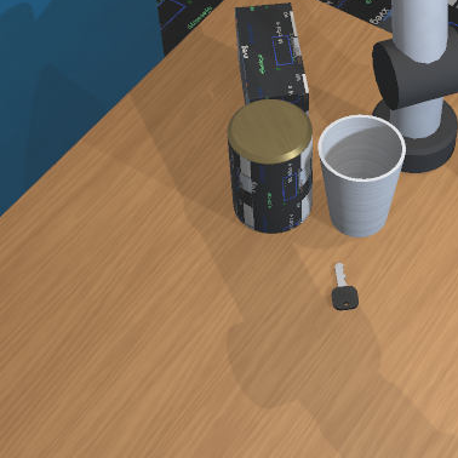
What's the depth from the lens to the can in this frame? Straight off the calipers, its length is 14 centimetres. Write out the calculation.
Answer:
True span ≈ 14.0 cm (your figure)
Opposite edges: (269, 99), (269, 233)
Apparent span = 233 - 99 = 134 px
Focal length ≈ 1170 px
Distance from the camera = focal length · true span / apparent span = 1170 · 14.0 / 134 = 122.2 cm
